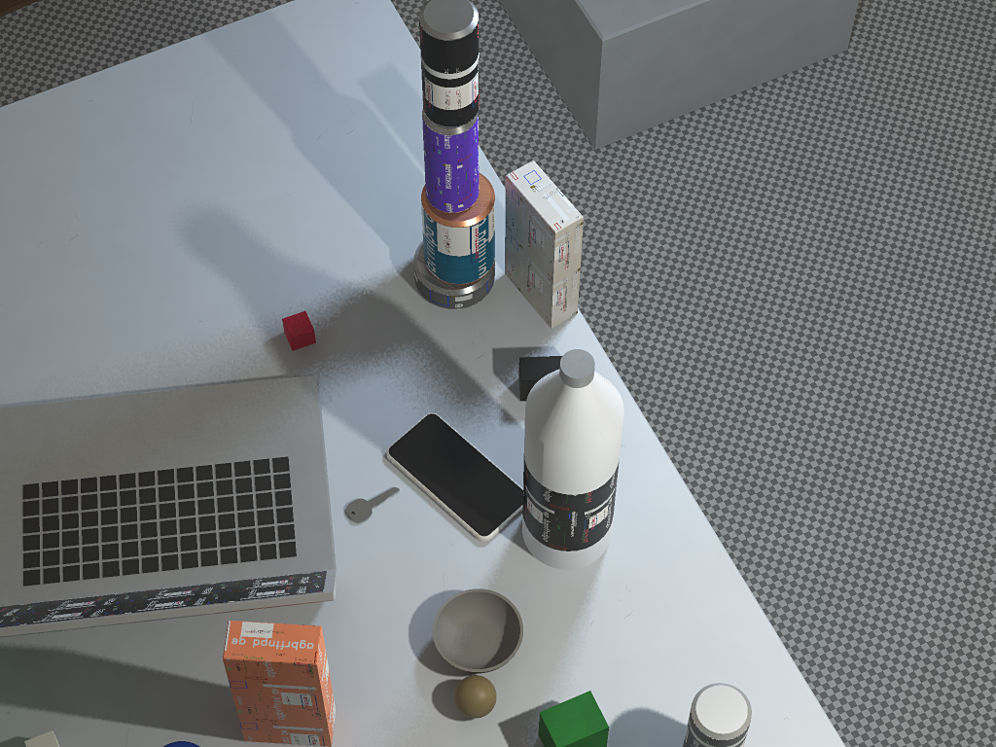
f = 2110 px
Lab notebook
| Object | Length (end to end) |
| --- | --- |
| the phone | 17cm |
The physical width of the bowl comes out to 10cm.
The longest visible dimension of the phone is 17cm.
